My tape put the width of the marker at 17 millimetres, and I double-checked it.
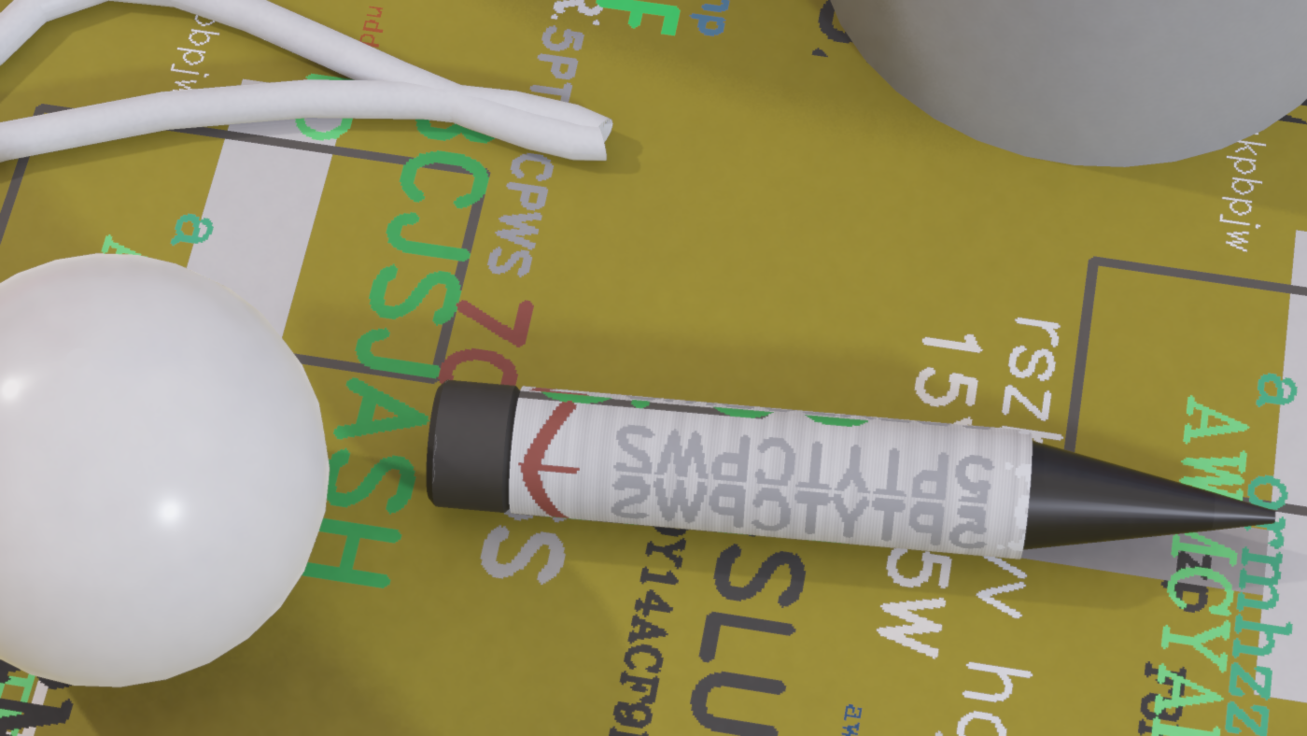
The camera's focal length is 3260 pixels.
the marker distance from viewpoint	433 millimetres
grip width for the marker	17 millimetres
